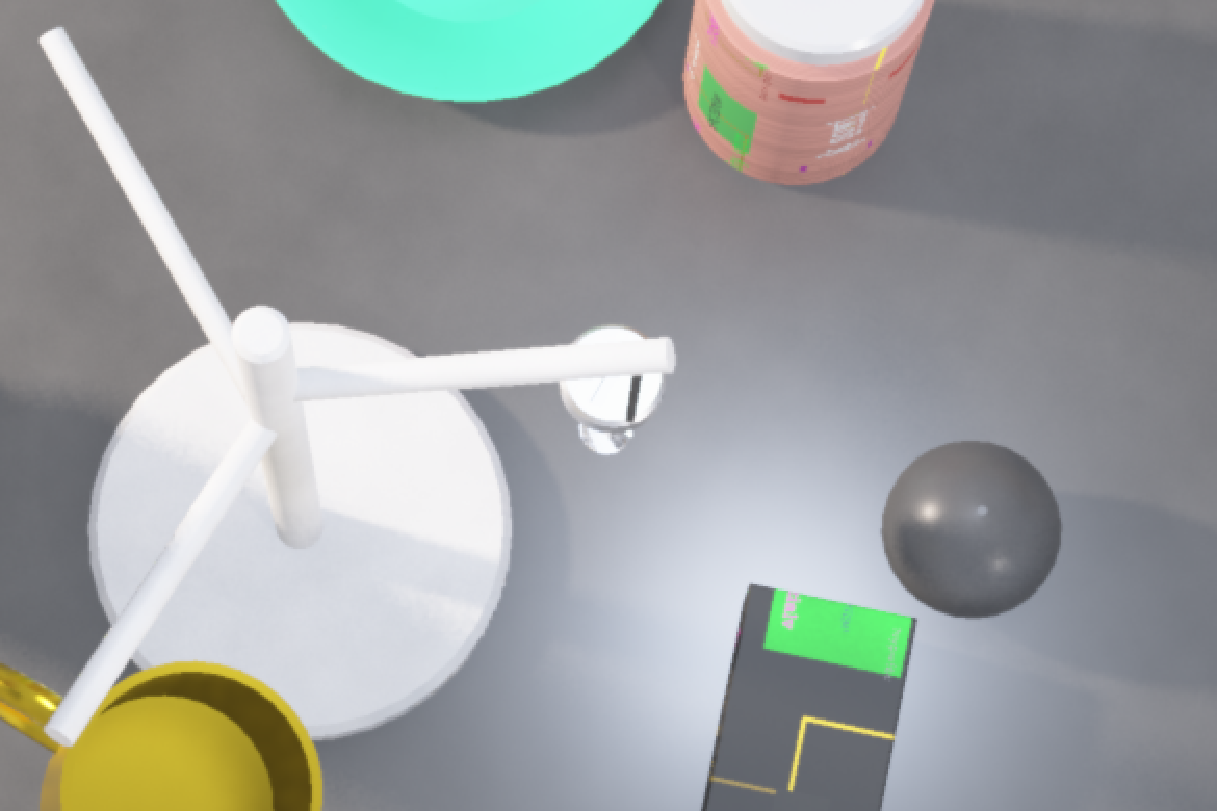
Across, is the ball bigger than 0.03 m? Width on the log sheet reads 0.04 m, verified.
Yep.
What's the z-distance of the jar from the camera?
~0.88 m.
